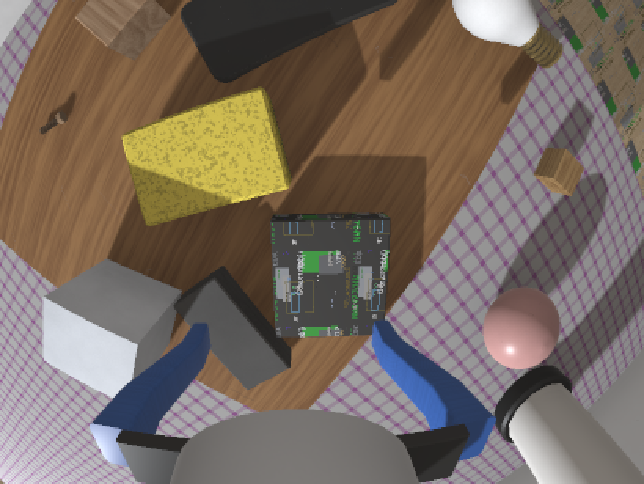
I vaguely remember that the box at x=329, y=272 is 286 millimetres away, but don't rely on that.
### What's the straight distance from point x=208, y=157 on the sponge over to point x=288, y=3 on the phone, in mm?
117 millimetres

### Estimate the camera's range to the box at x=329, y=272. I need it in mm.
219 millimetres

